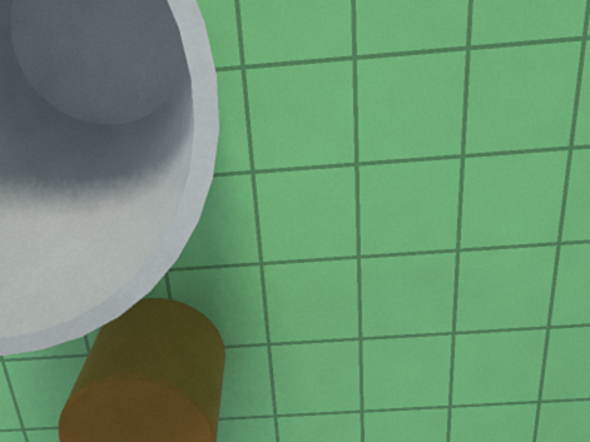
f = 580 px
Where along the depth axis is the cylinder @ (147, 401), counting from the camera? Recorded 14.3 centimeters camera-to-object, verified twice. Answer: 14.3 centimeters.
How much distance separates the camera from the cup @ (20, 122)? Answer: Around 13.2 centimeters.
